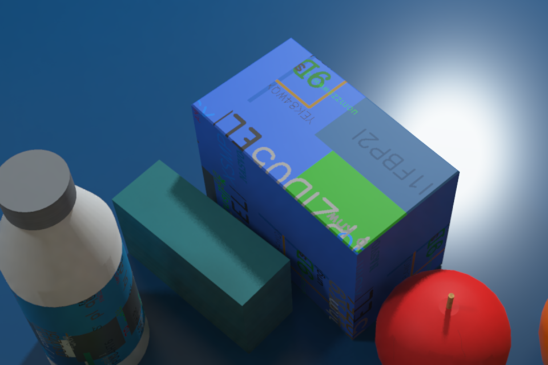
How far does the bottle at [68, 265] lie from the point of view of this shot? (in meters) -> 0.395
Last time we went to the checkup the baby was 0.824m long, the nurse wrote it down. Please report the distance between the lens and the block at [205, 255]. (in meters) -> 0.458
